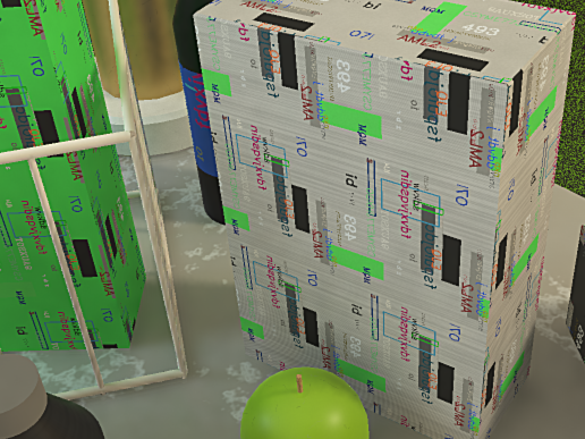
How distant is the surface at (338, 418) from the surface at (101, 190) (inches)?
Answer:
about 7 in
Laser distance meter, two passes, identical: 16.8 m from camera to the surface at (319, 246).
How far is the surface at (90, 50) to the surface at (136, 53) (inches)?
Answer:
about 7.6 in
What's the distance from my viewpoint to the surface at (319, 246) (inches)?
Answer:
That 16.8 m doesn't fit this picture. I'd estimate 16.8 in.
